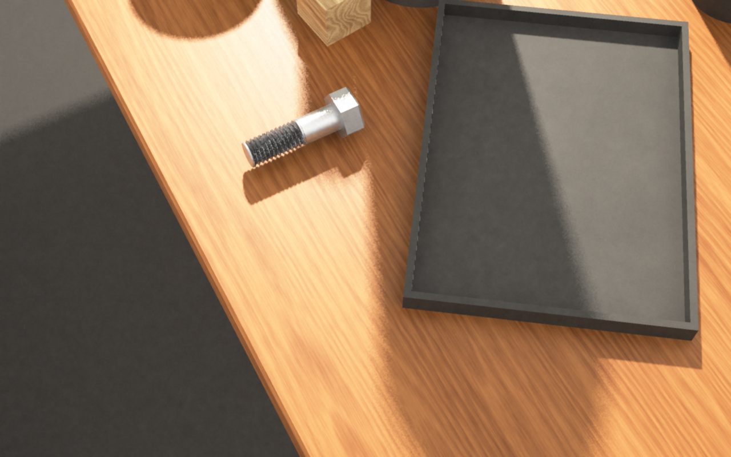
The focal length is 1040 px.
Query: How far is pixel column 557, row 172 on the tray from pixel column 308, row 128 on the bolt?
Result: Roughly 0.141 meters.
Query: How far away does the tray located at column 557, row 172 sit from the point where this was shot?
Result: Roughly 0.584 meters.
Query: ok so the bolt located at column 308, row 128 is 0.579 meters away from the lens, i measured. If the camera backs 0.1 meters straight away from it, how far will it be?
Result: 0.679 meters.
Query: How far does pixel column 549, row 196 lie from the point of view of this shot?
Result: Roughly 0.576 meters.
